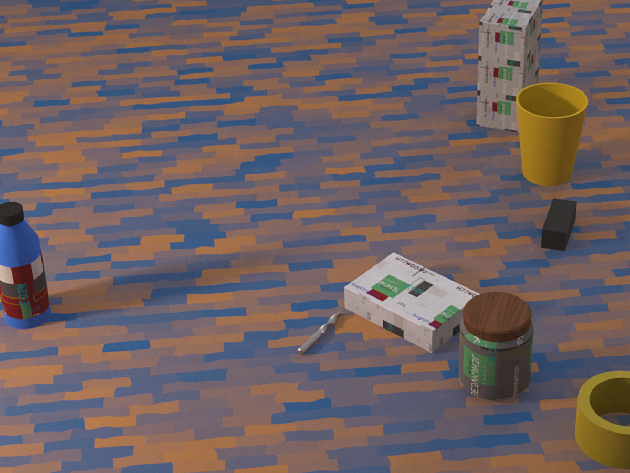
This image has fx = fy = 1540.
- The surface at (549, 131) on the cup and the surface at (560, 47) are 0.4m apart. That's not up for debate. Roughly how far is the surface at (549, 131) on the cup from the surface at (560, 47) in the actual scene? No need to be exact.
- 0.4m
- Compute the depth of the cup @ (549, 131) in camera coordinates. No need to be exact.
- 1.9m
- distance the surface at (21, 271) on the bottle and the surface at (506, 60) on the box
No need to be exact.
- 0.7m
